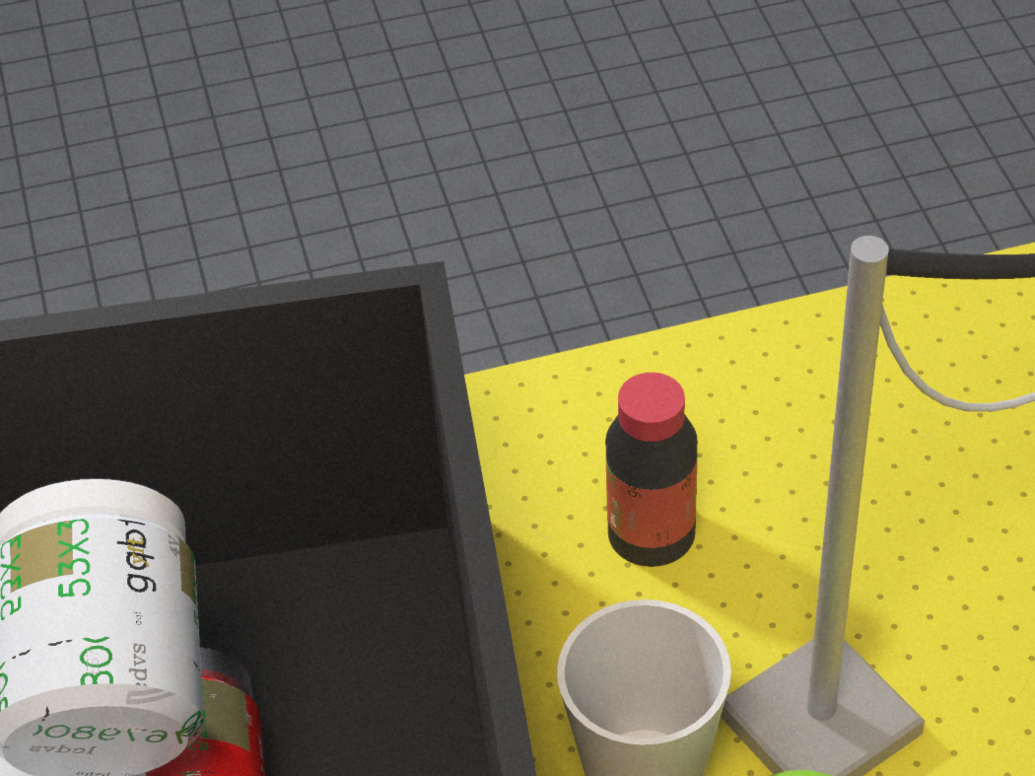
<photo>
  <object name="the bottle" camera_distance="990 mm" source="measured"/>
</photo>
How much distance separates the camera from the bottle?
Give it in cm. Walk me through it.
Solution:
Depth ≈ 99.0 cm, as given
Answer: 99.0 cm
